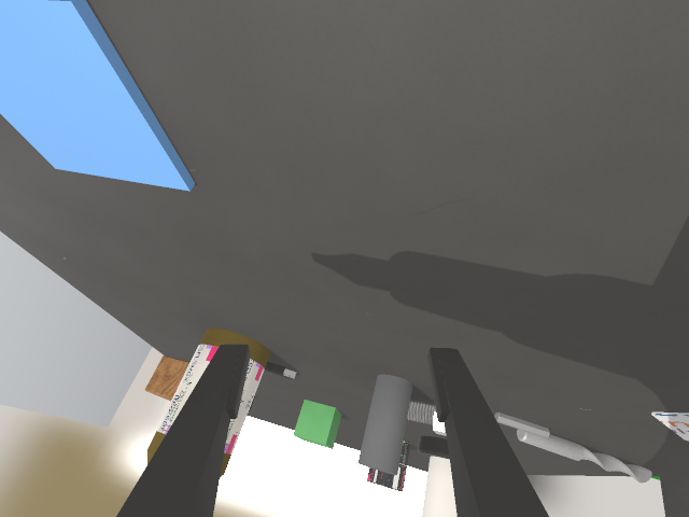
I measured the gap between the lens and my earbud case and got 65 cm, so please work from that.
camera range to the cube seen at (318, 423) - 48.4 cm
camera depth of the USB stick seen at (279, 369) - 36.2 cm
